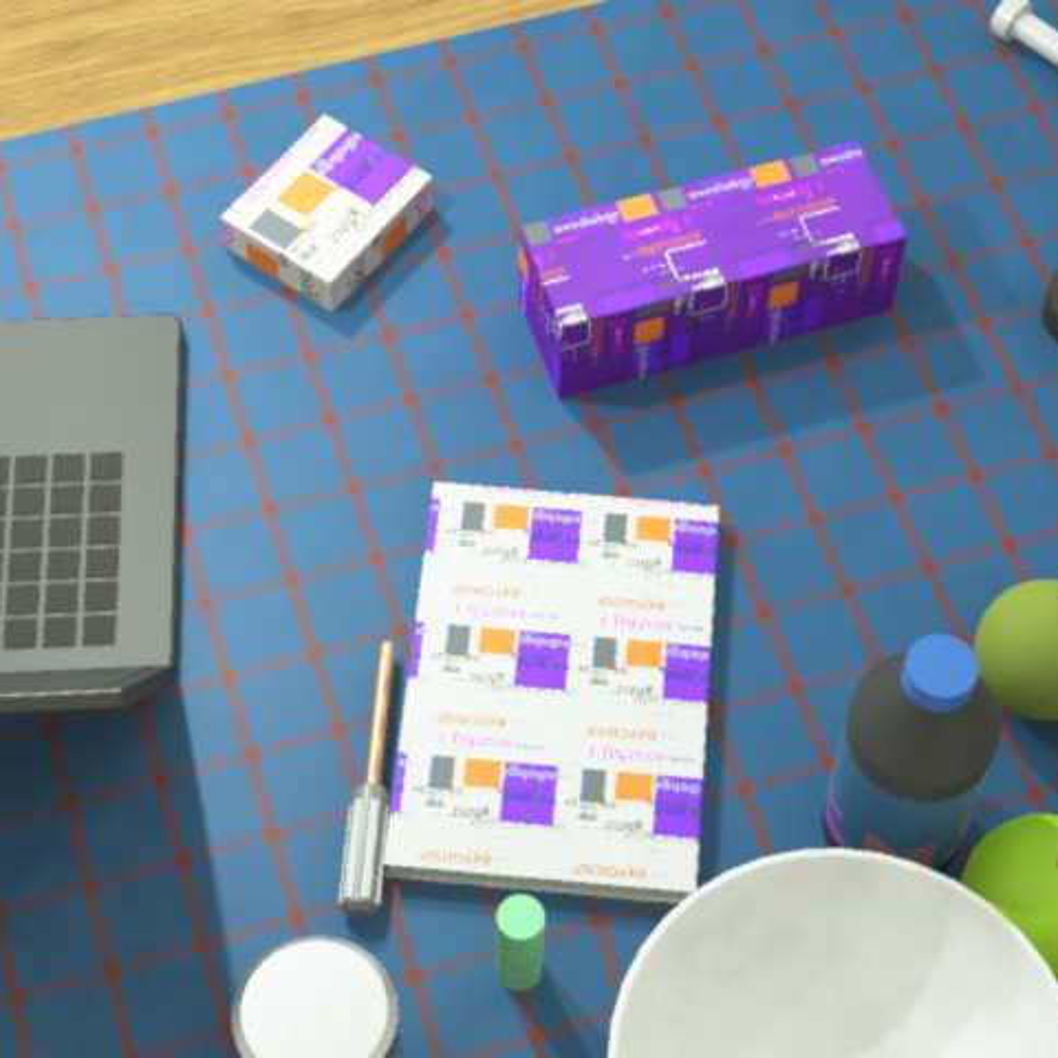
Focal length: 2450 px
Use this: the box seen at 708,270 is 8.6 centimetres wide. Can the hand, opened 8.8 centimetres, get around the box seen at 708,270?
yes
